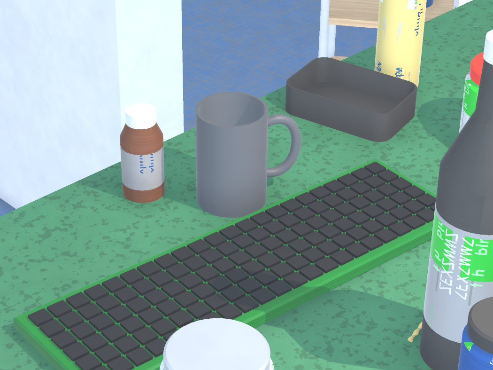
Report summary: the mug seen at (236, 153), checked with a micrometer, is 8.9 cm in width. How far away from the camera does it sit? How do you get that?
True size = 8.9 cm, as given
Edge pixels: (195, 155), (298, 153)
Apparent size = sqrt((298 - 195)**2 + (155 - 153)**2) = 103 px
Focal length ~ 1260 px
Distance = focal length * true size / apparent size = 1260 * 8.9 / 103 = 108.9 cm
